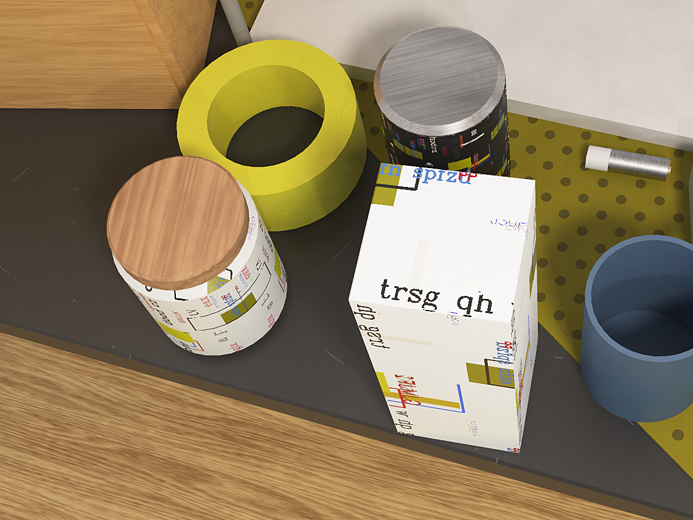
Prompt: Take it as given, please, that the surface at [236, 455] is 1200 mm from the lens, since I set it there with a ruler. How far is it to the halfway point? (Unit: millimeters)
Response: Going by the figure you gave, it's 600 mm.

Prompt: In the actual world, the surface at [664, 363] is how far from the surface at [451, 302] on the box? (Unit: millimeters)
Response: I get 109 mm.

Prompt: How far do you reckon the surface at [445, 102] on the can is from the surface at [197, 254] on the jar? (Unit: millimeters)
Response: 125 mm

